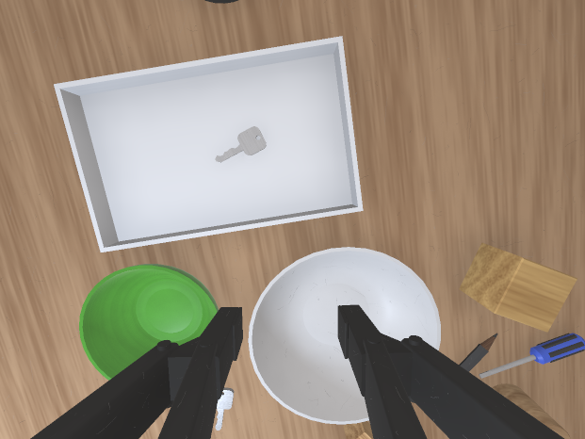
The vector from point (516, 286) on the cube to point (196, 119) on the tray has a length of 0.305 m.
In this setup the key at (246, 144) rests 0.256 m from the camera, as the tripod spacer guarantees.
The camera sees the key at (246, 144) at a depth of 0.256 m.
